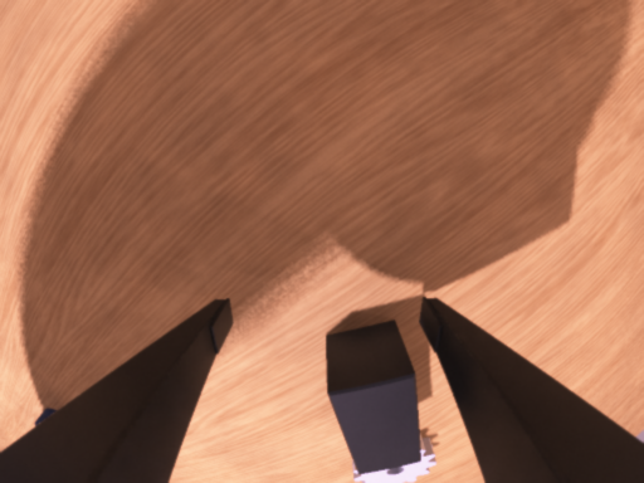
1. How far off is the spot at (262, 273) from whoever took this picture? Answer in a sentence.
The spot at (262, 273) sits about 117 millimeters away.
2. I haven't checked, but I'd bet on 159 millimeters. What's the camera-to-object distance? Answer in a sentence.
I'd estimate 117 millimeters.
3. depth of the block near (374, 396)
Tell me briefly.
Depth: 93 millimeters.
